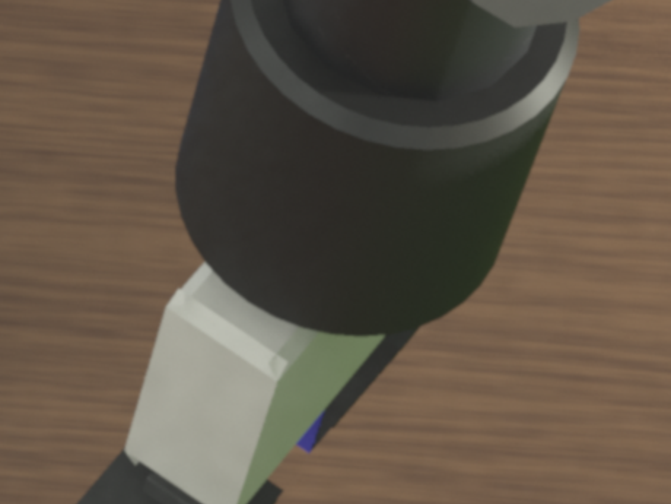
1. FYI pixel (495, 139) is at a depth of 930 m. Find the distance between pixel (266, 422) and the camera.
992 mm
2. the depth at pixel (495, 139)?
About 929 mm, going by the photo. Is 930 m a typo?
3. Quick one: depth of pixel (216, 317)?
979 mm
